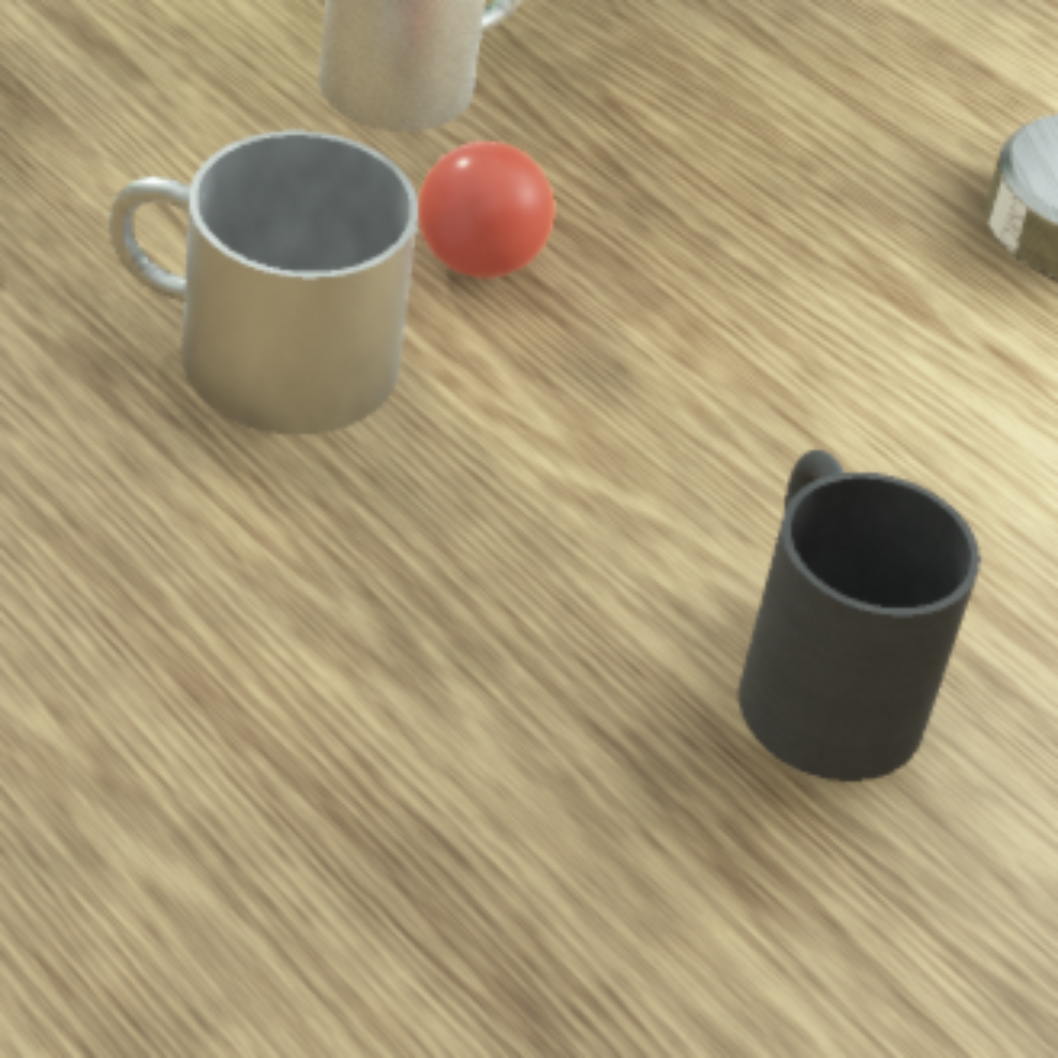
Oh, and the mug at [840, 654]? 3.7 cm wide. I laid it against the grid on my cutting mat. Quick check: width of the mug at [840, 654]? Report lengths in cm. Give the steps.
True size = 3.7 cm, as given
No estimate is needed, so the answer is 3.7 cm.
